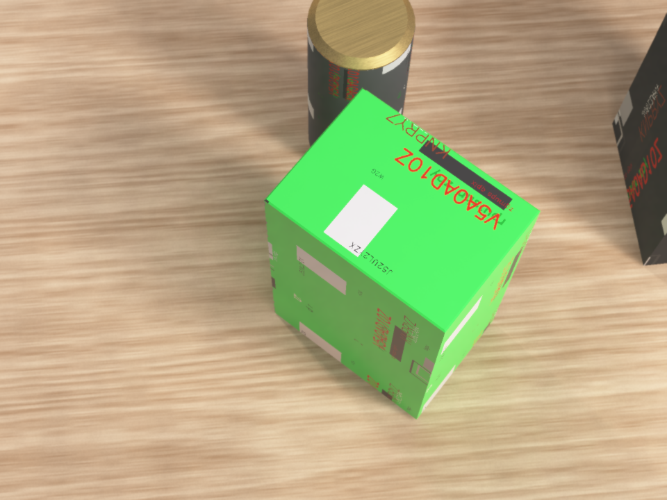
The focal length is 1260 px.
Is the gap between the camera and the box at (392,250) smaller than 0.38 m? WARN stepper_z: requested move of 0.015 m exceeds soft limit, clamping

No.

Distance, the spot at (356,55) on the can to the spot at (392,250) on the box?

About 0.113 m.

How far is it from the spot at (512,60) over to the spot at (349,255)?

About 0.266 m.

